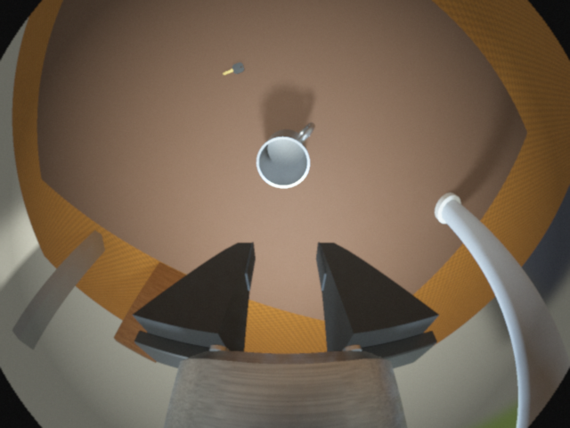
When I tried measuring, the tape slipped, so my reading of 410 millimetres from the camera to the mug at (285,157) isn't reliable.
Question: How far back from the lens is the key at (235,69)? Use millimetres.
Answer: 318 mm

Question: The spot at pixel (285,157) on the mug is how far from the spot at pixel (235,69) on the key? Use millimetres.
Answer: 215 mm

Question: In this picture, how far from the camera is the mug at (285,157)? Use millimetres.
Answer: 409 mm

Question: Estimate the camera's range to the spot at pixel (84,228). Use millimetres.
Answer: 1558 mm

